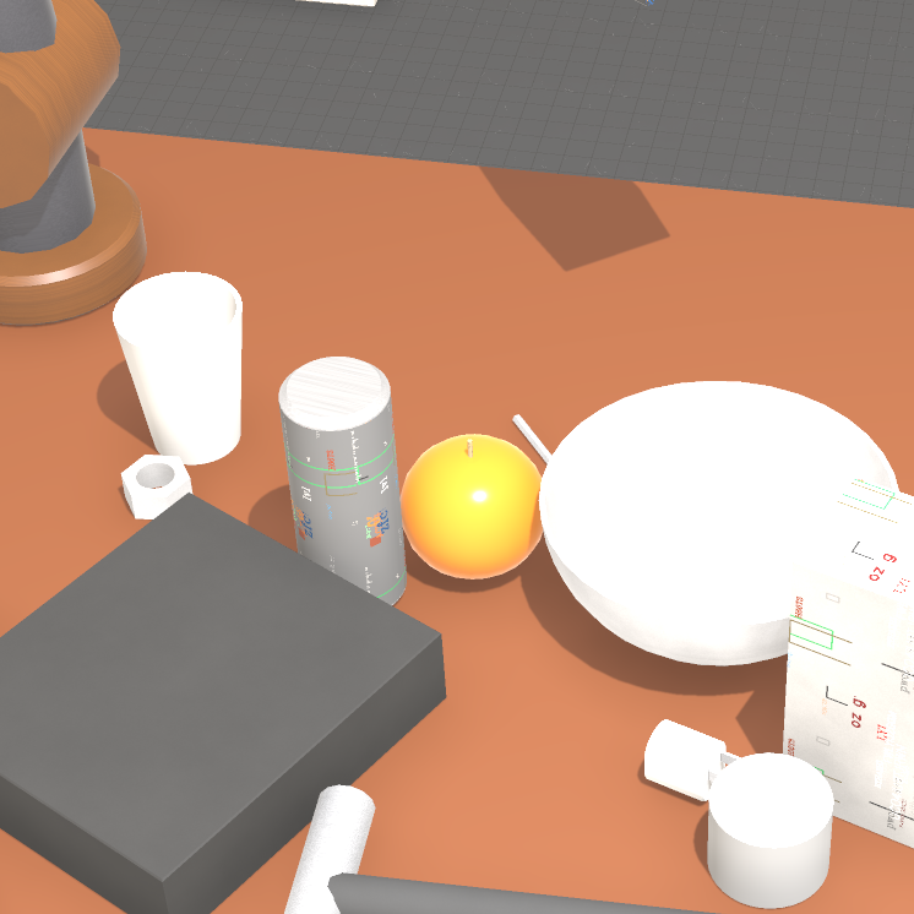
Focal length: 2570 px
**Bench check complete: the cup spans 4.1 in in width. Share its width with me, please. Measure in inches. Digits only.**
4.1

